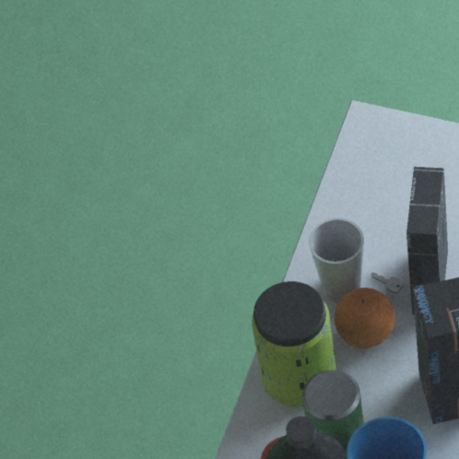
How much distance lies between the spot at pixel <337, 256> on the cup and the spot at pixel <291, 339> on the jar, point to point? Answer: Approximately 0.7 ft.
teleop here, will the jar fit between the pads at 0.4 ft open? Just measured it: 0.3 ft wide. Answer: Yes.
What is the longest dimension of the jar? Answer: Approximately 0.4 ft.
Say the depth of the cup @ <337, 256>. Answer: Approximately 10.8 ft.
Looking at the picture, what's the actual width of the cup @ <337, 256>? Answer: Approximately 0.2 ft.
